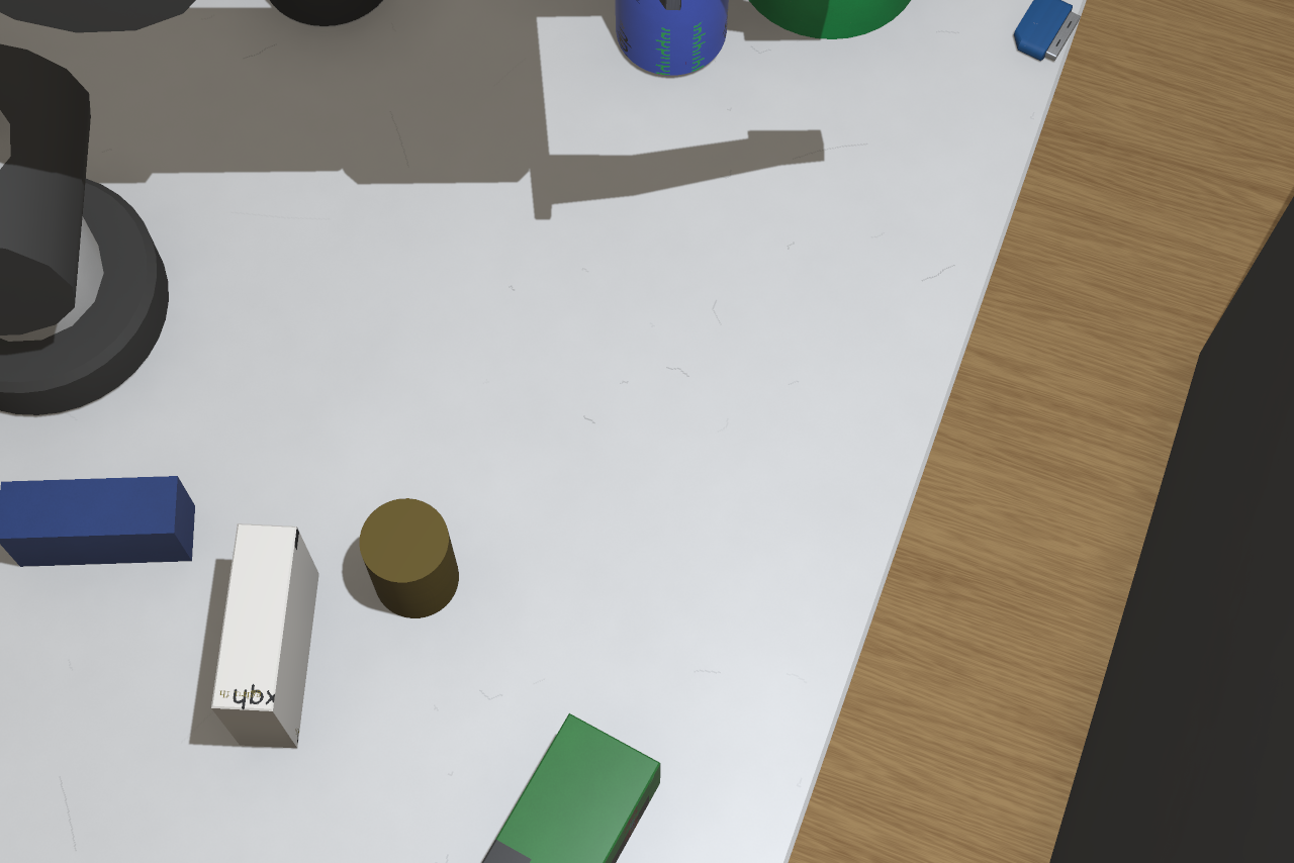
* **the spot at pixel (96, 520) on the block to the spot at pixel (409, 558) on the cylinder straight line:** 15.2 centimeters.
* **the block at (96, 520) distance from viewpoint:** 93 centimeters.
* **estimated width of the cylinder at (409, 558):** 3.9 centimeters.
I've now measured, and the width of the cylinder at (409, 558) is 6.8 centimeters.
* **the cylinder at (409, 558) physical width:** 6.8 centimeters.
